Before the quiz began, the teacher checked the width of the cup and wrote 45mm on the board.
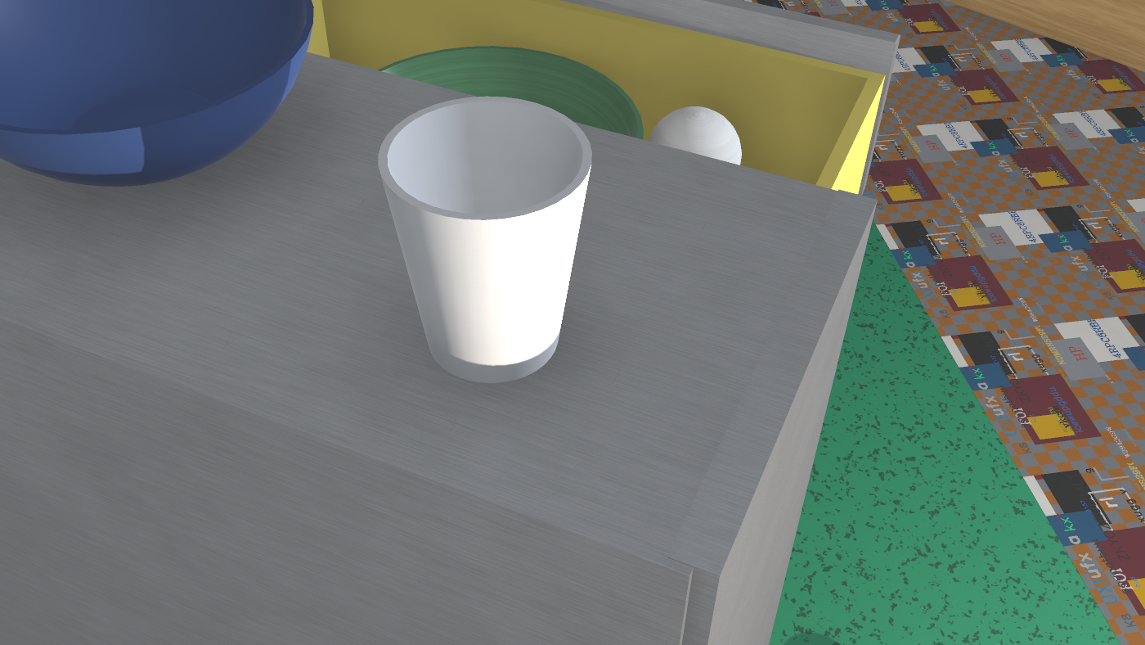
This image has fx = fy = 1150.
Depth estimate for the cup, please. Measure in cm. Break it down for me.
Physical size: about 4.5 cm (given)
Opposite edges: (405, 261), (582, 212)
Size in pixels = sqrt((582 - 405)^2 + (261 - 212)^2) = 184 px
Distance from the camera = focal length * physical size / size in pixels = 1150 * 4.5 / 184 = 28.1 cm
